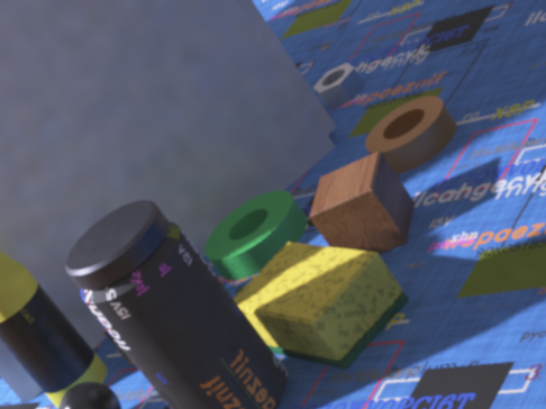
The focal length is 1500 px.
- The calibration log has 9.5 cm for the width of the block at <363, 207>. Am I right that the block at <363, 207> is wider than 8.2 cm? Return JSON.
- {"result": true}
